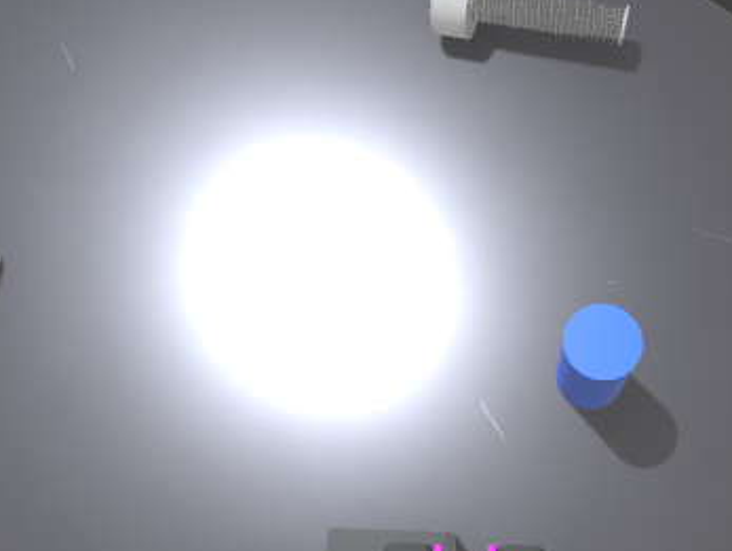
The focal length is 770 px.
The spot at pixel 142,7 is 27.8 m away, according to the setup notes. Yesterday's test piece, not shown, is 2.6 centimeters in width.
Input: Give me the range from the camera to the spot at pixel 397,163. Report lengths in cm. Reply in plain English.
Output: Looks like 23.9 centimeters.
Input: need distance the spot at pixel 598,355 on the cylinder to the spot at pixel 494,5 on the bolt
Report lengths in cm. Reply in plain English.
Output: 12.1 centimeters or so.
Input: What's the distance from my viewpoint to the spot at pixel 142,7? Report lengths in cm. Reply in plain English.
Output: 27.8 m can't be right. It looks like about 27.8 centimeters.
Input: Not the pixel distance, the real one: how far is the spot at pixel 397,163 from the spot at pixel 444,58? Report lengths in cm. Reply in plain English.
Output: 4 centimeters
